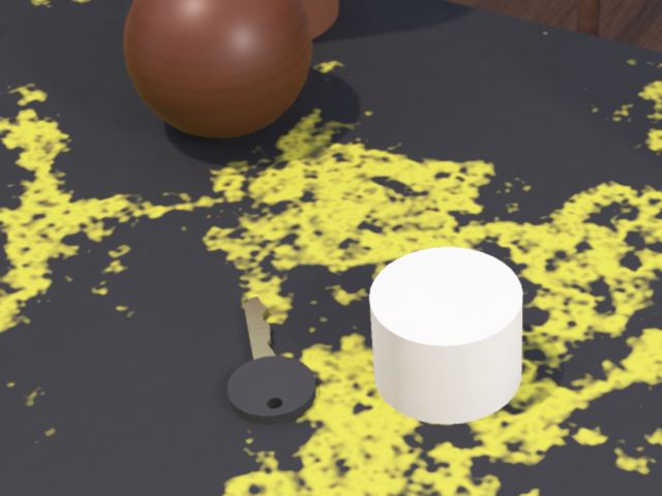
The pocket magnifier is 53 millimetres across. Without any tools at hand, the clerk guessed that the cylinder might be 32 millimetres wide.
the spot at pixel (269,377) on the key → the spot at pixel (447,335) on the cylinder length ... 53 millimetres
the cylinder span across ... 37 millimetres
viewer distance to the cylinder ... 425 millimetres
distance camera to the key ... 449 millimetres
